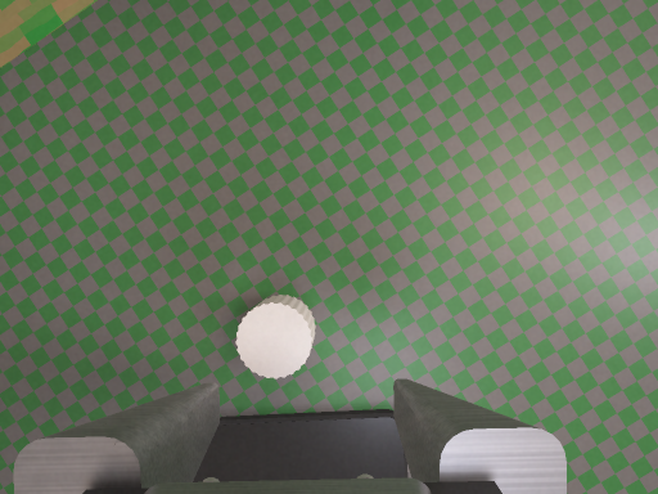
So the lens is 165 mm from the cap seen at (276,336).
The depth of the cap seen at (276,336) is 165 mm.
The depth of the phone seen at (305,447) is 183 mm.
